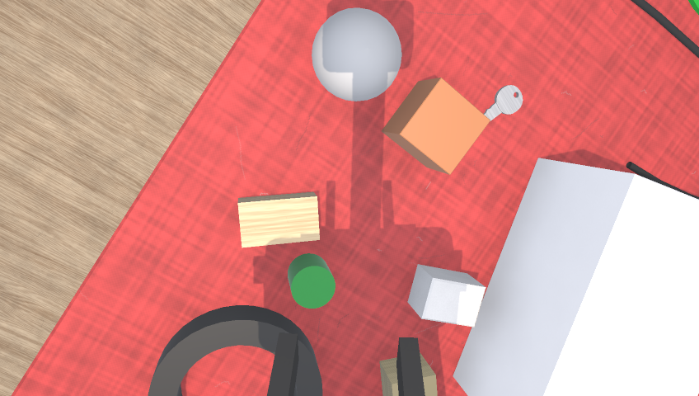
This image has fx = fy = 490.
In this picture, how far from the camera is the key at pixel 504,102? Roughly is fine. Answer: The camera is 0.34 metres from the key at pixel 504,102.
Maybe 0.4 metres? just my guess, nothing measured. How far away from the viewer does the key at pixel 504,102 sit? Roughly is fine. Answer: About 0.34 metres.
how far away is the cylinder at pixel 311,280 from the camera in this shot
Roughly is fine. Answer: It's 0.31 metres away.
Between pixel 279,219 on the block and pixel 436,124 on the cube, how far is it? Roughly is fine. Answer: About 0.11 metres.
